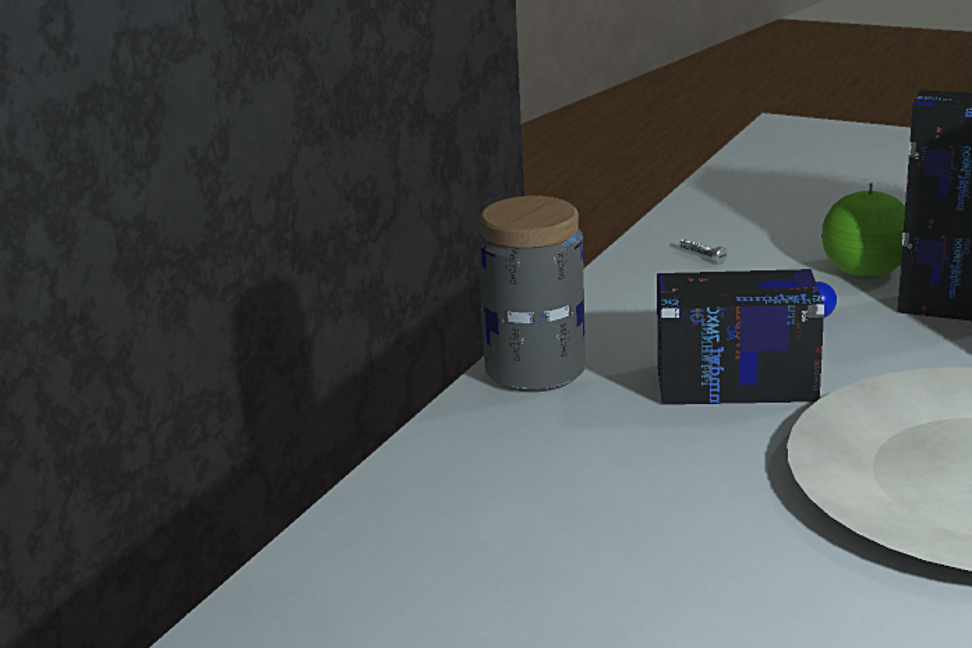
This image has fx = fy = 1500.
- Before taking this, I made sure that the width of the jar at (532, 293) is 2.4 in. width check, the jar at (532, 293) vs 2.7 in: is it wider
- no
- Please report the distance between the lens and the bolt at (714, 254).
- The depth is 42.3 in.
